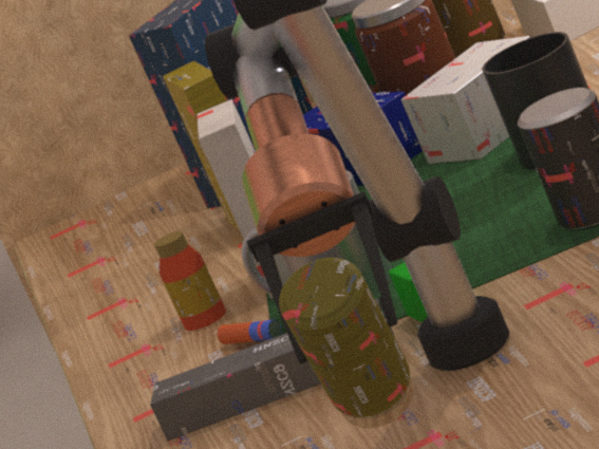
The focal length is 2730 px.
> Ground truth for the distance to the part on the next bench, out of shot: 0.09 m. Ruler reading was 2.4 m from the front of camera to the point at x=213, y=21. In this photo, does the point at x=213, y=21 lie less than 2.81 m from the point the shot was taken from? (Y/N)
Y
